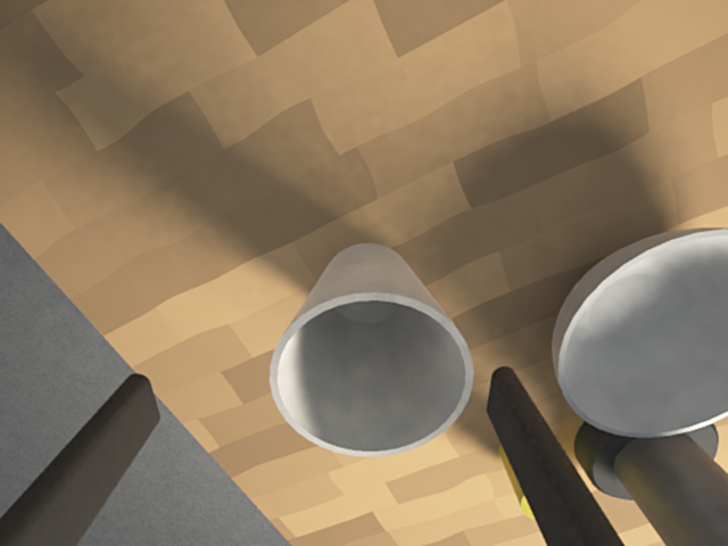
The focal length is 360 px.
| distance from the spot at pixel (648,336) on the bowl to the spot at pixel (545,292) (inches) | 3 |
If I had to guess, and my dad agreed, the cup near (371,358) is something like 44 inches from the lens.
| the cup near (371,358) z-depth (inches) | 7.9 |
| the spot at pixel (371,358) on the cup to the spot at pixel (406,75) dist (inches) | 5.8 |
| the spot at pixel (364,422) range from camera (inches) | 6.5 |
